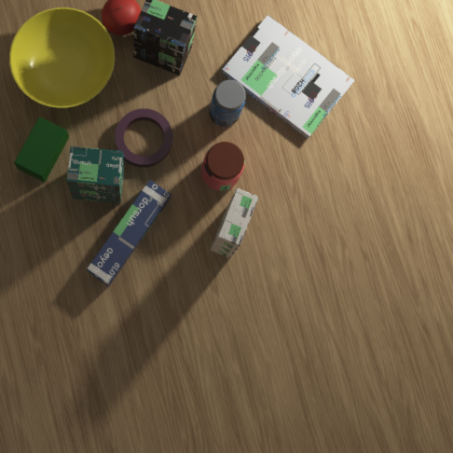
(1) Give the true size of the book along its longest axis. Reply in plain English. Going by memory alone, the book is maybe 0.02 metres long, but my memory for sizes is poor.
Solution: 0.21 metres end to end.
